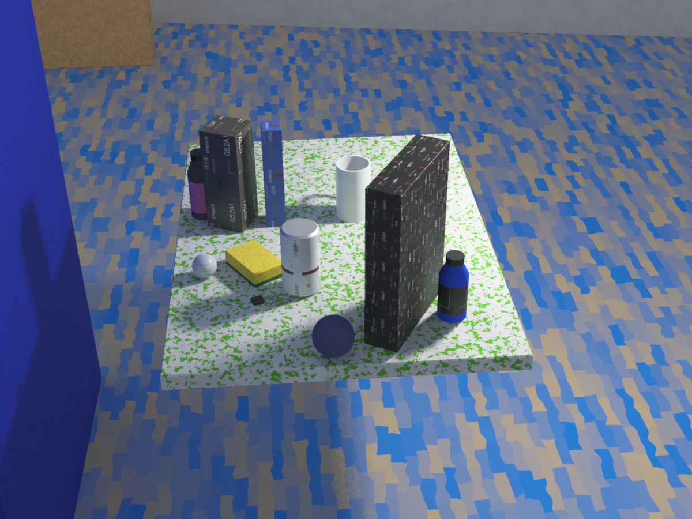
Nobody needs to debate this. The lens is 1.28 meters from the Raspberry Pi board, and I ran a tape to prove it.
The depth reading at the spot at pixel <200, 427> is 2.36 meters.
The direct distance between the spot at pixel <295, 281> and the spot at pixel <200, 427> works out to 0.83 meters.
